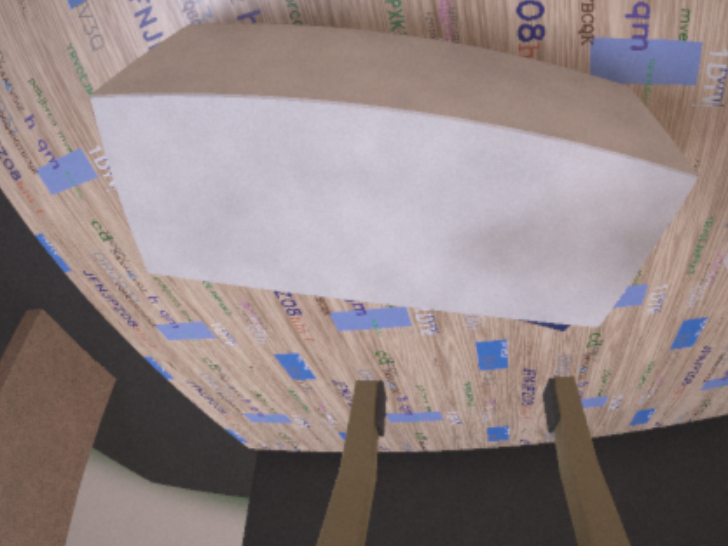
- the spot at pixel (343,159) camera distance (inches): 5.7
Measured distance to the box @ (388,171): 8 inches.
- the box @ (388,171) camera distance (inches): 8
